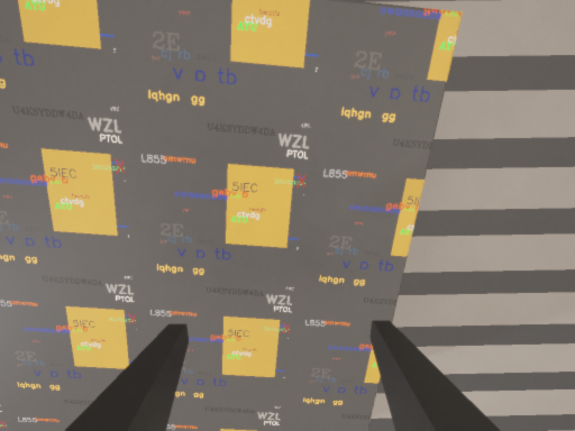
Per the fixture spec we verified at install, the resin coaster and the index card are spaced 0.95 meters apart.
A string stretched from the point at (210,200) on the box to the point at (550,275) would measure 0.201 meters.
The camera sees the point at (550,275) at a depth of 0.202 meters.
